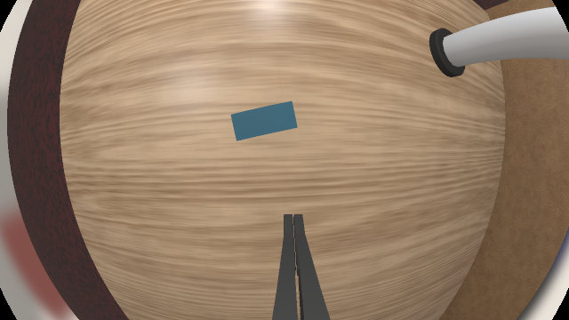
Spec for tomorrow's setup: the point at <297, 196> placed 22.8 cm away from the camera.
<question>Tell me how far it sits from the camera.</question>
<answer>24.7 cm</answer>
